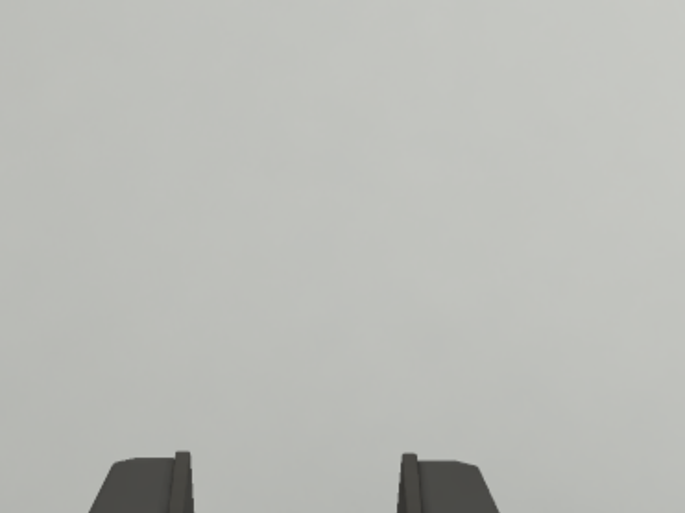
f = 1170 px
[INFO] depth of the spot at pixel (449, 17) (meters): 0.128
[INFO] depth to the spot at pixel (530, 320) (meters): 0.119
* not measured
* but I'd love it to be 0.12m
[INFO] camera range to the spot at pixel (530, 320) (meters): 0.119
